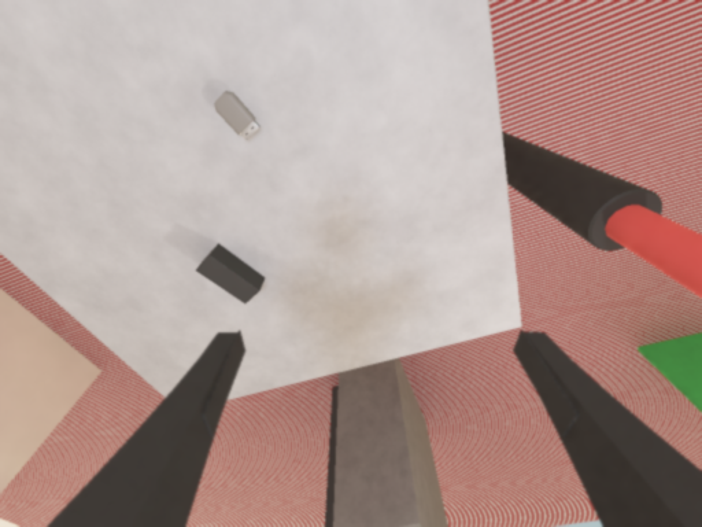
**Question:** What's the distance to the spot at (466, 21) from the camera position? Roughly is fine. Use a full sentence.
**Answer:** Along the camera's viewing axis, the spot at (466, 21) is 0.31 m out.

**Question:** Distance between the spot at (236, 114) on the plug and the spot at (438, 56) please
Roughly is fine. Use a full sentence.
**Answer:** A string stretched from the spot at (236, 114) on the plug to the spot at (438, 56) would measure 0.23 m.

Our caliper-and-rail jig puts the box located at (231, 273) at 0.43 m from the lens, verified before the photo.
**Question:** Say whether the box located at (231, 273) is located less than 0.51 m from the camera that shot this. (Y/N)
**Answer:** Y.

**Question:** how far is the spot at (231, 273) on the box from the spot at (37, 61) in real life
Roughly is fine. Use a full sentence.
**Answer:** From the spot at (231, 273) on the box to the spot at (37, 61) it is 0.3 m.

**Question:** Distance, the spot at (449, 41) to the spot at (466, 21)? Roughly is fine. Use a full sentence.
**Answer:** The 3D distance between the spot at (449, 41) and the spot at (466, 21) comes to 0.02 m.

